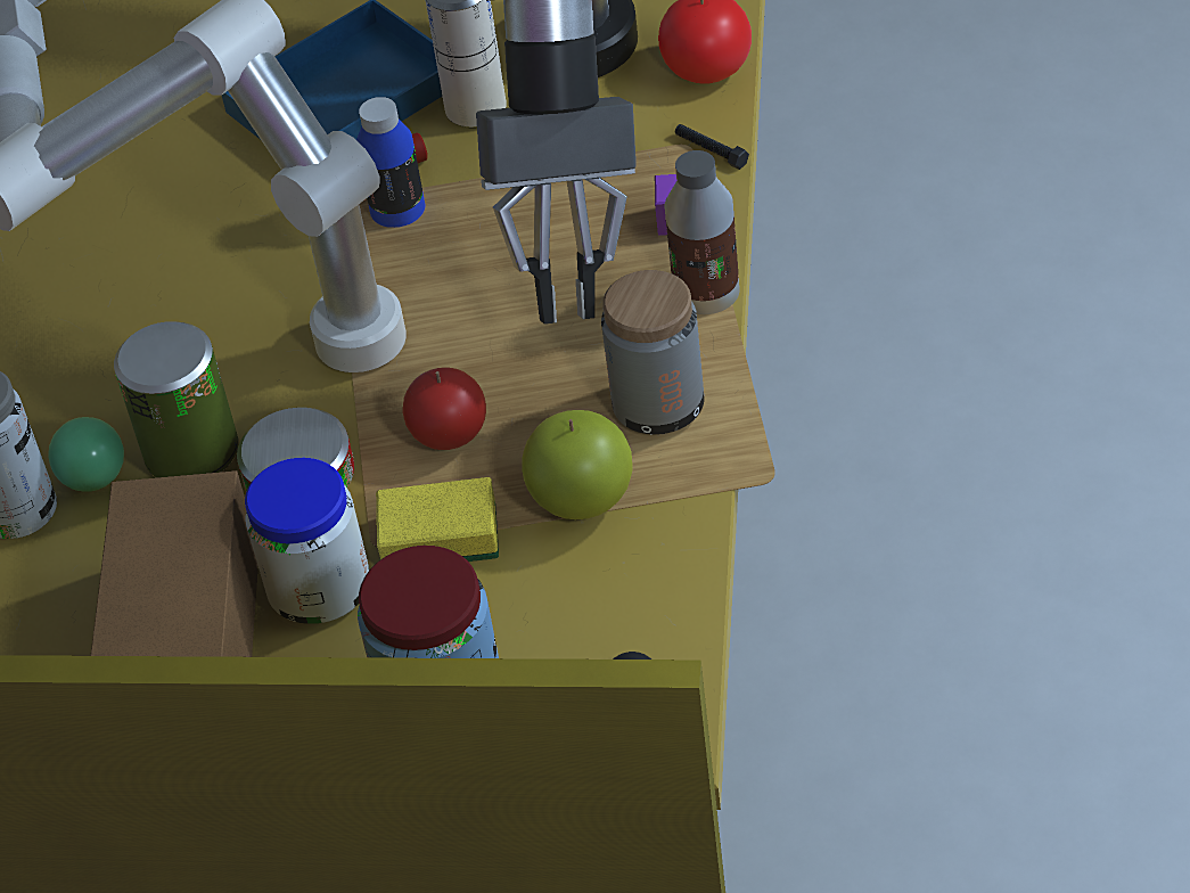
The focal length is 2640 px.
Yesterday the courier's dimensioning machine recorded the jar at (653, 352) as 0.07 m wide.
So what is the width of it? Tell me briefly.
From what you told me, 0.07 m.
